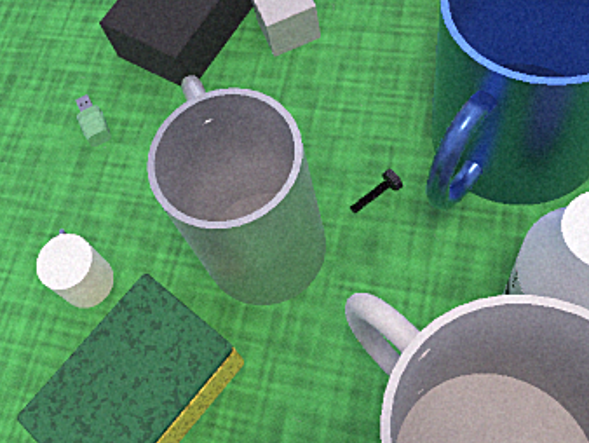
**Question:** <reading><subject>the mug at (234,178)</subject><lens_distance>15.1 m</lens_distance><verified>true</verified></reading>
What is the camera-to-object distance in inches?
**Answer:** It looks closer to 15.1 inches, so I'd double-check that 15.1 m.

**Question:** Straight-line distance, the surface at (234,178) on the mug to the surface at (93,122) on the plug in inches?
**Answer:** around 4.1 inches

